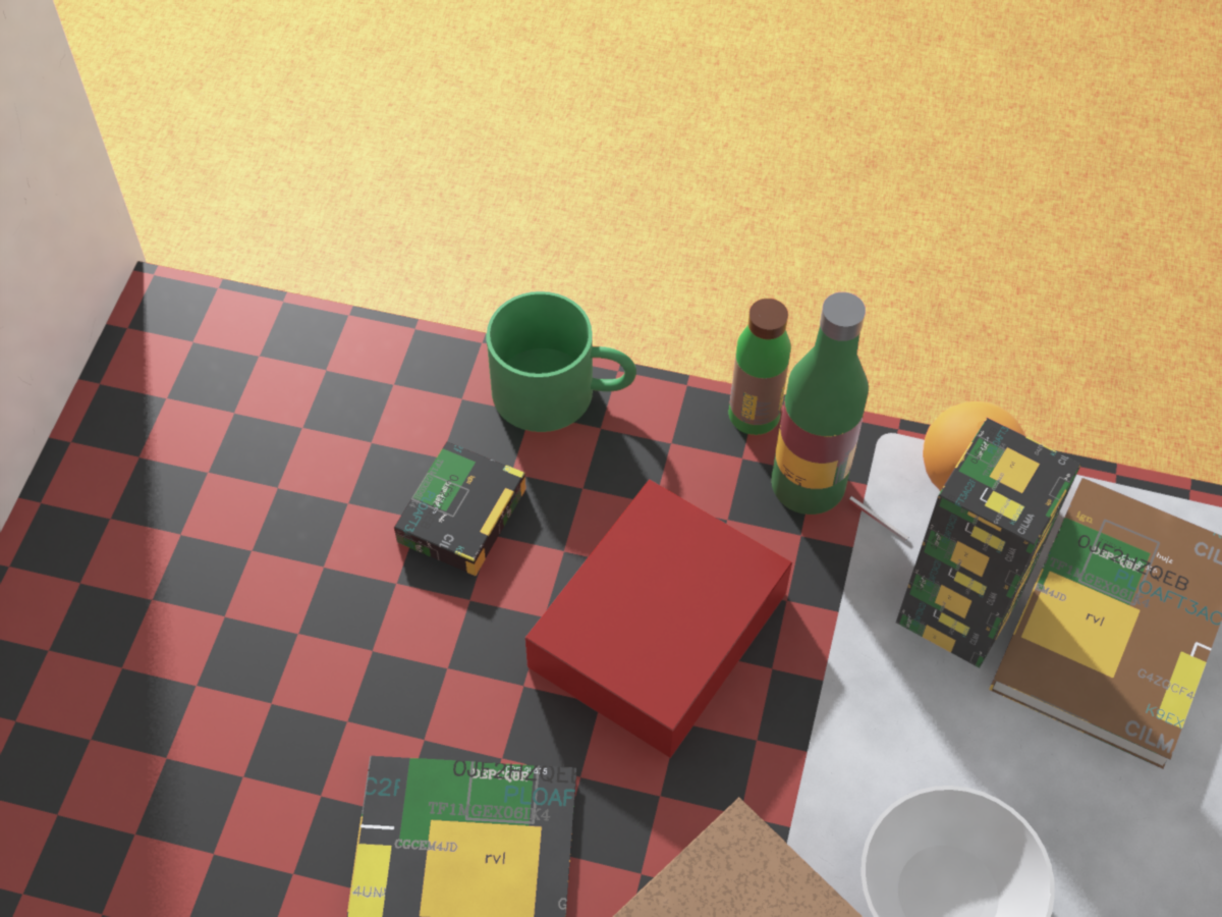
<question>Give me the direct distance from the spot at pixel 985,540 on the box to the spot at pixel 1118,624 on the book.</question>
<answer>199 millimeters</answer>
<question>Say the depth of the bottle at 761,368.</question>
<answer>1312 millimeters</answer>
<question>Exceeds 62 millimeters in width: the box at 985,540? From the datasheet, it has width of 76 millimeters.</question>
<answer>Yes</answer>
